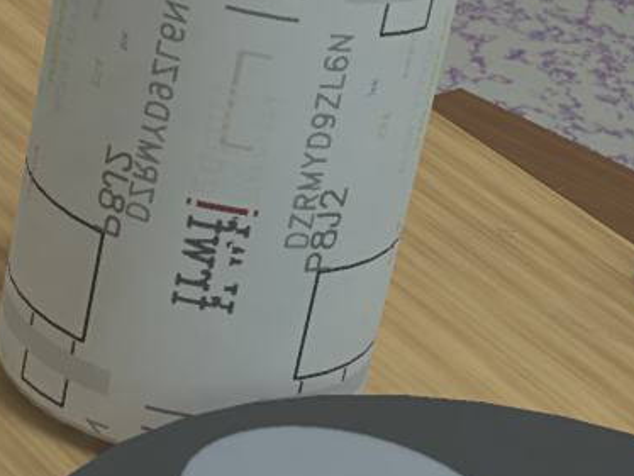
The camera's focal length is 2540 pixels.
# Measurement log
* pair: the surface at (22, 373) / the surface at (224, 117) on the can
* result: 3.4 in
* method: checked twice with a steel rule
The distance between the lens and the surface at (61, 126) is 21.8 in.
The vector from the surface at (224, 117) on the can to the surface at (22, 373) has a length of 3.4 in.
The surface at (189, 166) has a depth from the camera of 21.2 in.
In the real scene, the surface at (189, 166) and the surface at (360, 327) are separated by 2.5 in, point to point.
